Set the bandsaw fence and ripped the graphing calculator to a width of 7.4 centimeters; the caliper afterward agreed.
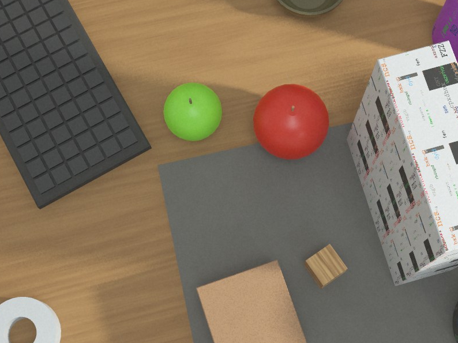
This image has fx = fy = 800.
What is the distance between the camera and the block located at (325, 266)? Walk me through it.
Real span: about 3.2 cm
Opposite edges: (311, 276), (338, 256)
Span in pixels = sqrt((338 - 311)^2 + (276 - 256)^2) = 34 px
Distance = focal length * real span / span in pixels = 800 * 3.2 / 34 = 75.3 cm
